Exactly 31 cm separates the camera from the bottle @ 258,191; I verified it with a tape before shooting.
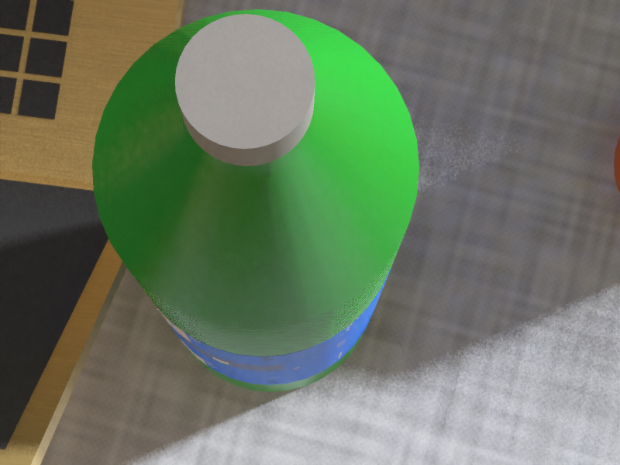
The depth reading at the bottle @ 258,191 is 31 cm.
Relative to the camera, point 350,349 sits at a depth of 53.9 cm.
